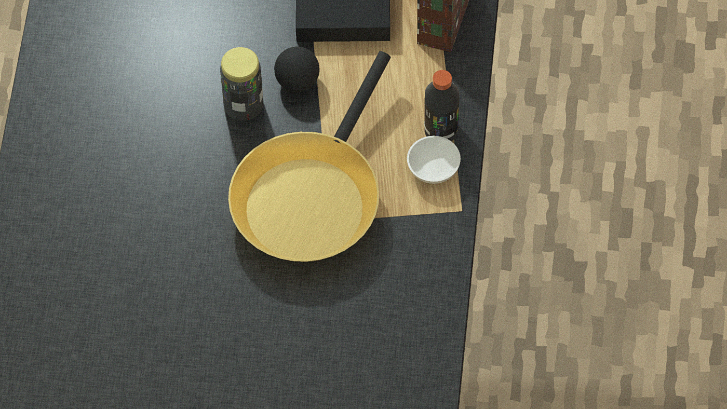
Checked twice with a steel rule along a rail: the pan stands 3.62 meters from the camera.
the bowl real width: 0.06 meters
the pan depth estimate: 3.62 meters
